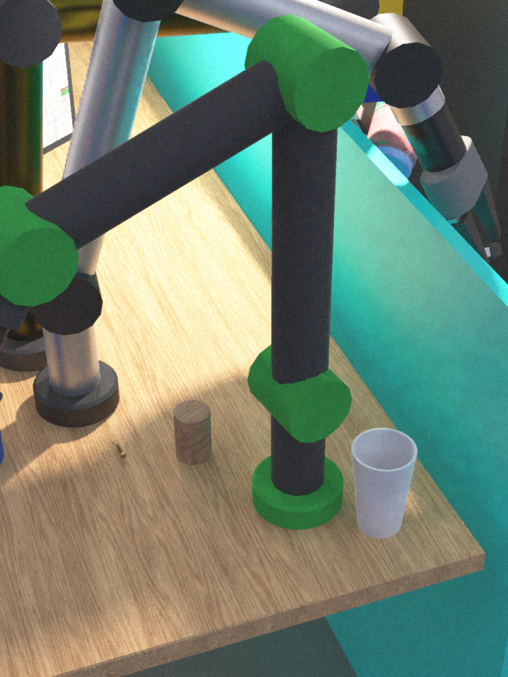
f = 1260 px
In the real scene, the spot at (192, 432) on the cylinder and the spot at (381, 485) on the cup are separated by 0.25 m, point to point.
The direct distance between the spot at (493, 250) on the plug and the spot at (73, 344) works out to 0.54 m.
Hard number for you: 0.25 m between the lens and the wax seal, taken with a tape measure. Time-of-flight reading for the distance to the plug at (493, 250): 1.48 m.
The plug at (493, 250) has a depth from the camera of 1.48 m.
